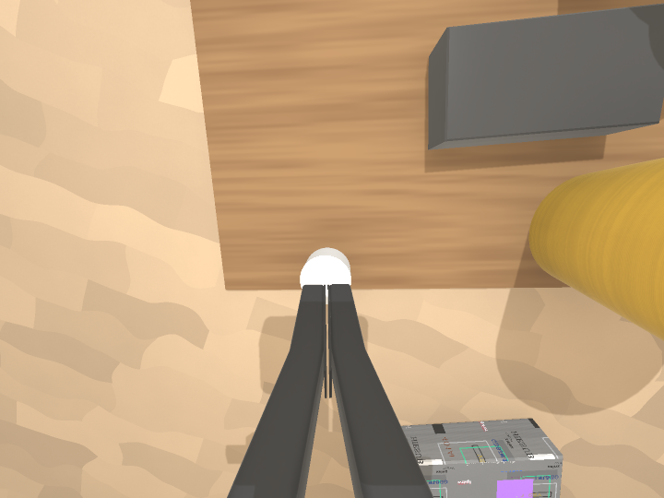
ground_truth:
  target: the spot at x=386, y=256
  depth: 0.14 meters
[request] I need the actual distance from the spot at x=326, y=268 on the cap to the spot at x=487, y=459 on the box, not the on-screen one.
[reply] 0.136 meters
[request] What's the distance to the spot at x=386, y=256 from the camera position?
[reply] 0.14 meters
